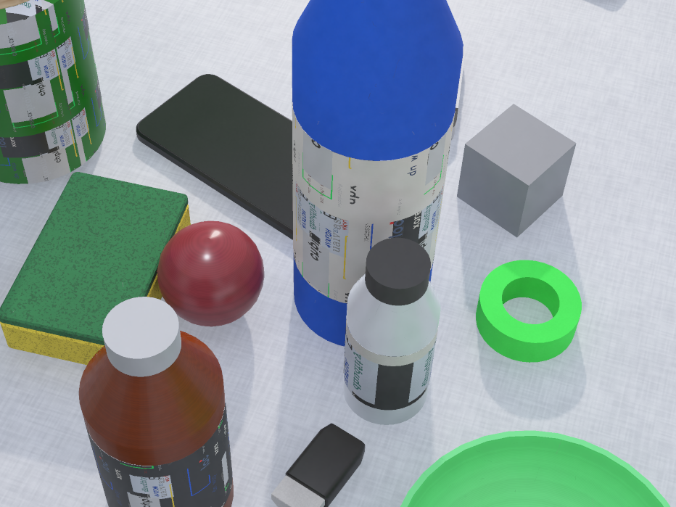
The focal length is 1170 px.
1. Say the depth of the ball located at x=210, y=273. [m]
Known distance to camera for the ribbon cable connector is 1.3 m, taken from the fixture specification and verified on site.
0.601
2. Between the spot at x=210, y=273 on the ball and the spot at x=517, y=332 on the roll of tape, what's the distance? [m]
0.166
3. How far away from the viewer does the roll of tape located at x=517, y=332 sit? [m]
0.629
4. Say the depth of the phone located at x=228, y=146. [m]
0.716
